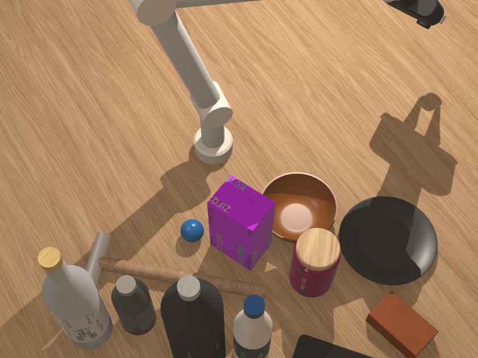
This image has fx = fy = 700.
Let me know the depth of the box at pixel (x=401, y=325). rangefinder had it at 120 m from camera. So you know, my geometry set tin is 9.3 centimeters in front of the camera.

That 120 m doesn't fit this picture. I'd estimate 117.4 centimeters.

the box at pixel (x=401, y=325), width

Roughly 6.8 centimeters.

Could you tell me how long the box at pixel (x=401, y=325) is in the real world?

Roughly 10.2 centimeters.

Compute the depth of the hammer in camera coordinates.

Roughly 122.6 centimeters.

